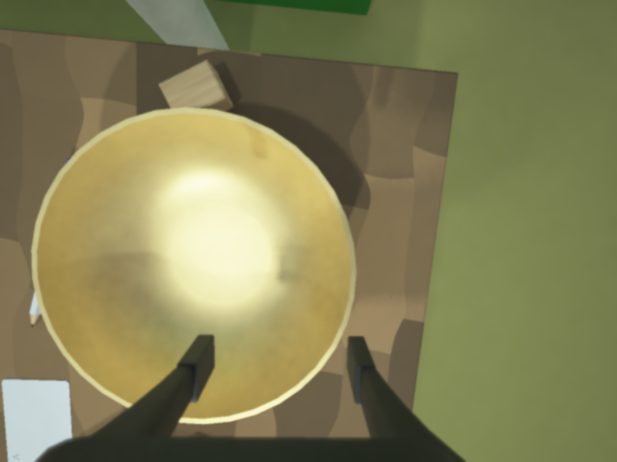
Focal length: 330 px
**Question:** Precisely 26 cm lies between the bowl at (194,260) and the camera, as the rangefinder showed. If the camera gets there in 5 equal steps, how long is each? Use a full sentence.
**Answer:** It works out to 5.2 cm.

